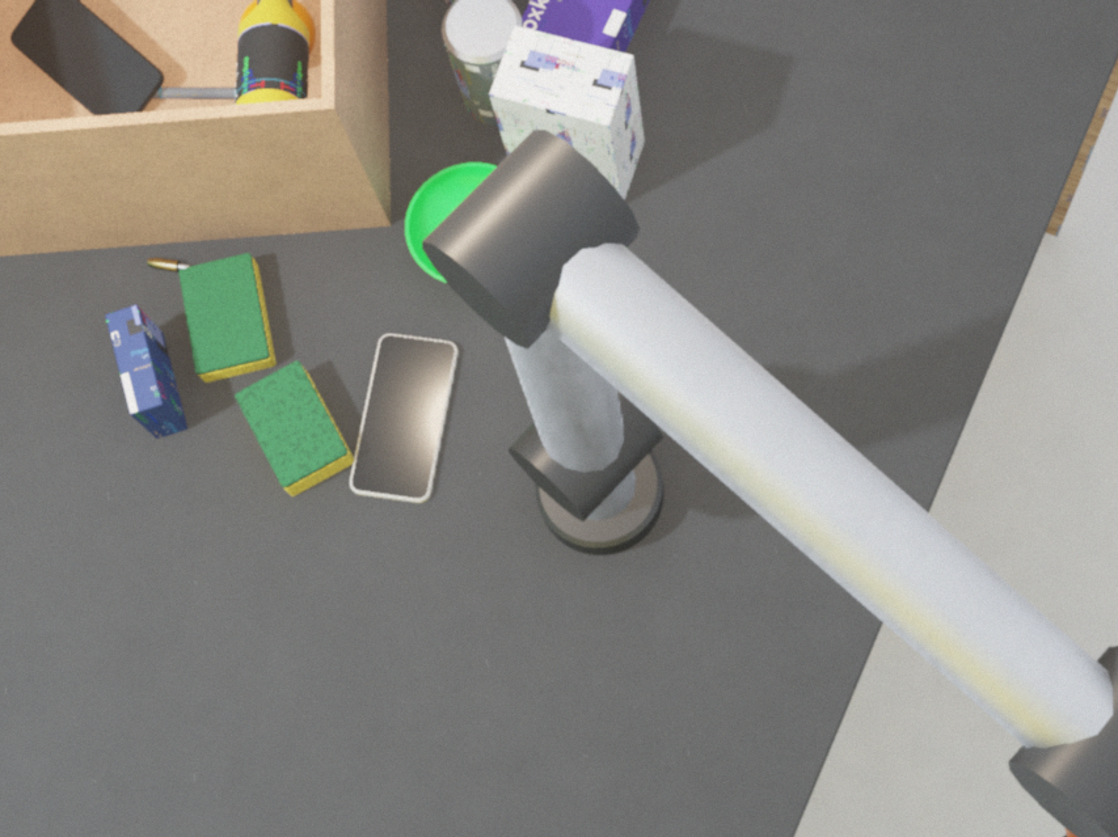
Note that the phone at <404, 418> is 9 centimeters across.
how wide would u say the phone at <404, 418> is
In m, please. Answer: 0.09
